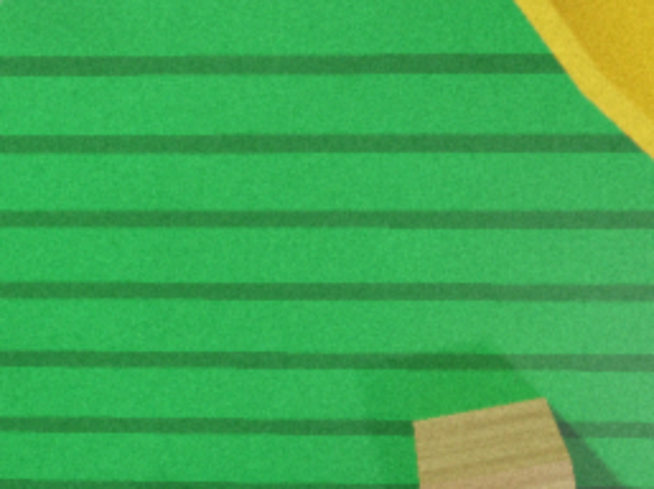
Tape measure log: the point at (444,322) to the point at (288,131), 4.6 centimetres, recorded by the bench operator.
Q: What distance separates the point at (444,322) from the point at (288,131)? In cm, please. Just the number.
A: 4.6
